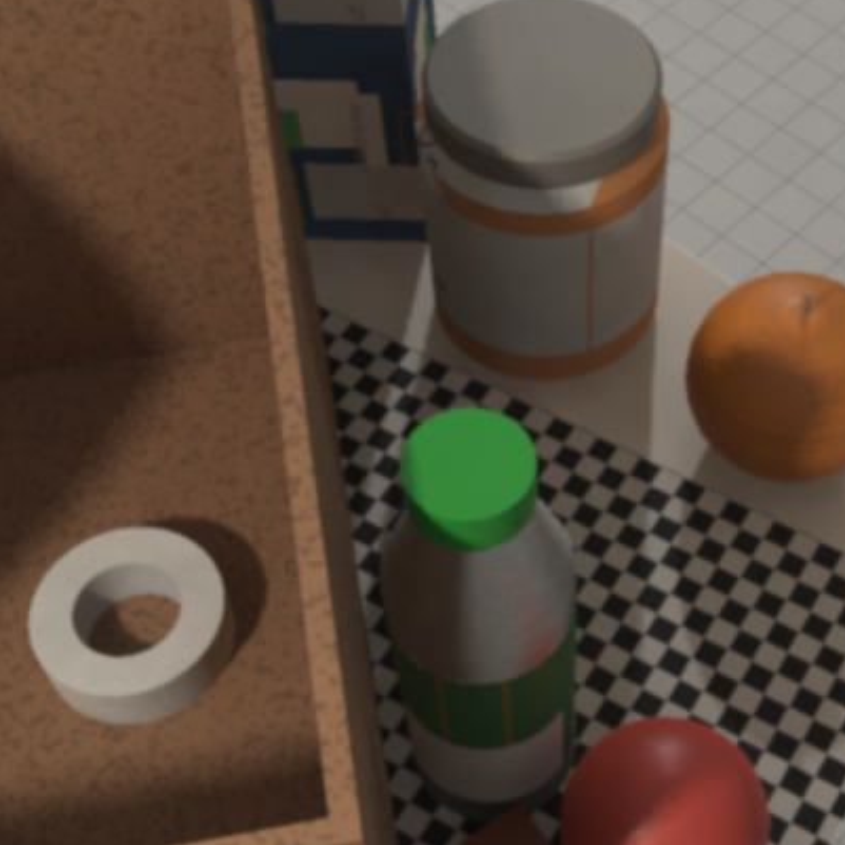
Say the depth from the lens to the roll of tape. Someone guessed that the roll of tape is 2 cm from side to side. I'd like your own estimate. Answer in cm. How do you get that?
Physical size ≈ 5.5 cm
Edges: (45, 669), (220, 581)
Size in pixels = √((220 - 45)² + (669 - 581)²) = 196 px
Focal length ≈ 1610 px
Depth = focal length · physical size / size in pixels = 1610 · 5.5 / 196 = 45.2 cm
